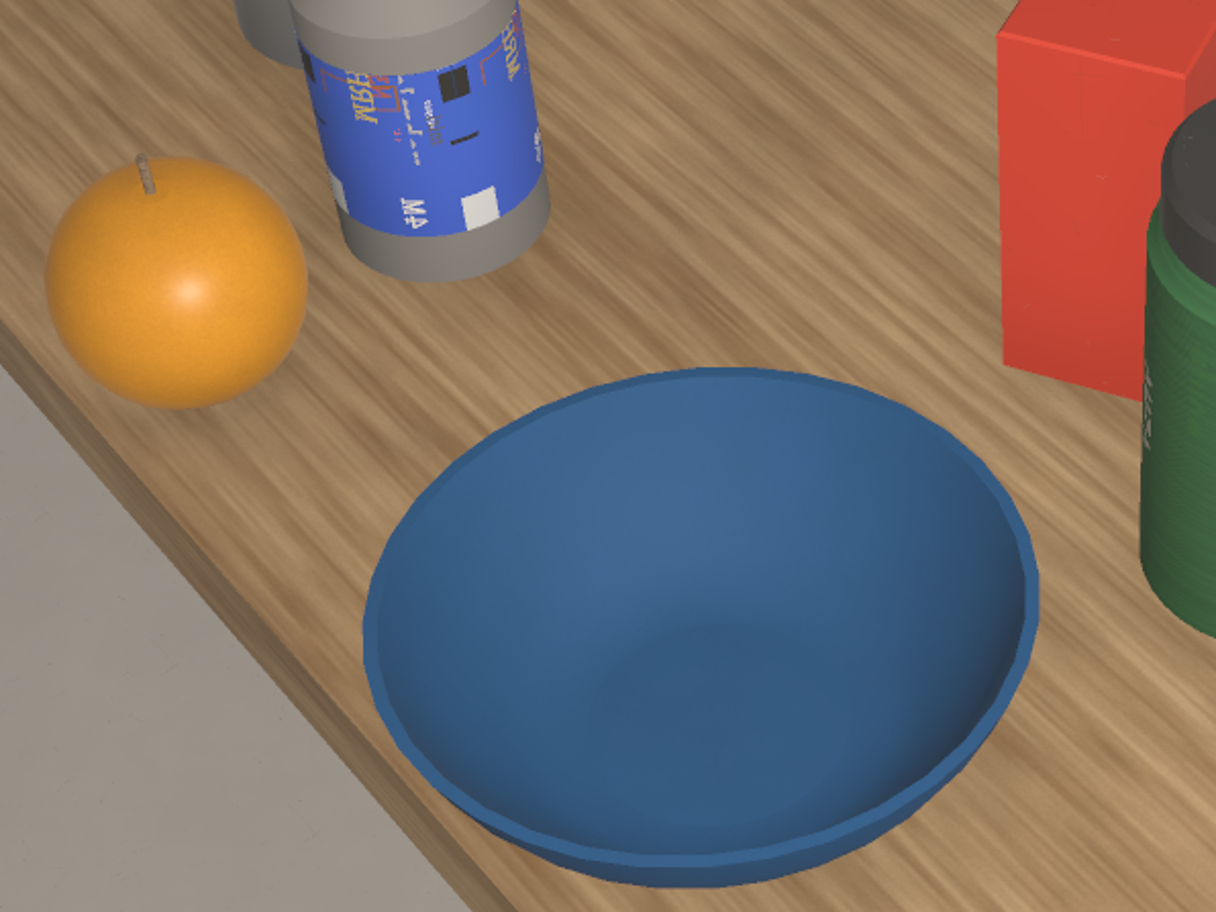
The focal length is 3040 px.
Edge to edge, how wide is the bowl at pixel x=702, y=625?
13.9 cm.

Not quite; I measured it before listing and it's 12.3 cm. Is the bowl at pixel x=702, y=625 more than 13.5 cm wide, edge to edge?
No.

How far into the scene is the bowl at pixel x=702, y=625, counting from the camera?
60 cm.

